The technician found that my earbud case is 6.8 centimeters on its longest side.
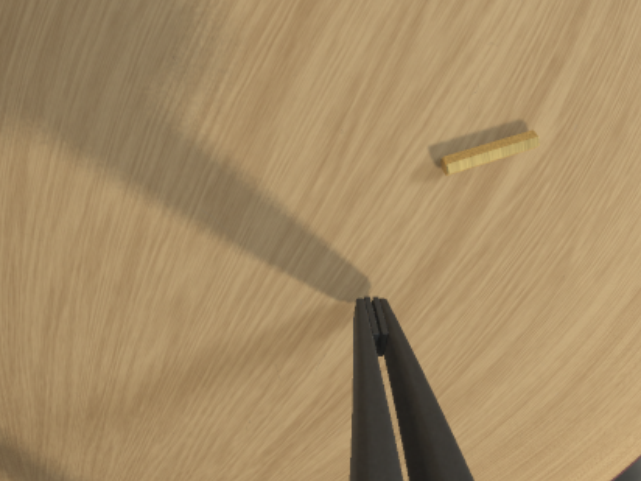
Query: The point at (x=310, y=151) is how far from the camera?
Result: Roughly 12.5 centimeters
